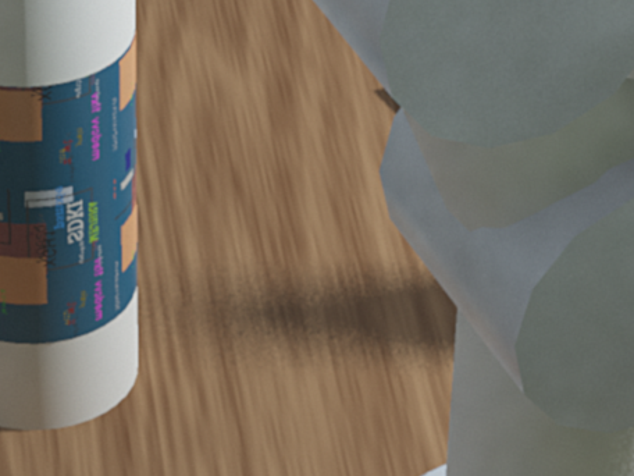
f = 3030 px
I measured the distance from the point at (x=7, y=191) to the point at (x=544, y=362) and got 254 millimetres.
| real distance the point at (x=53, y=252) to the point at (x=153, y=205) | 177 millimetres. |
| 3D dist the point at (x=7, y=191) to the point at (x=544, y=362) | 254 millimetres. |
